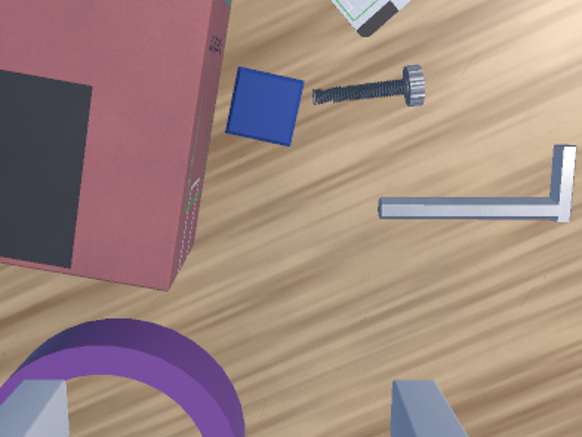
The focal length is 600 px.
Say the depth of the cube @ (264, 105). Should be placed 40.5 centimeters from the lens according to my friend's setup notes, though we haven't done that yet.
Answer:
Close to 19.6 centimeters.
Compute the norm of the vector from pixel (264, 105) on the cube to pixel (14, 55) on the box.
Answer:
The distance is about 7.6 centimeters.
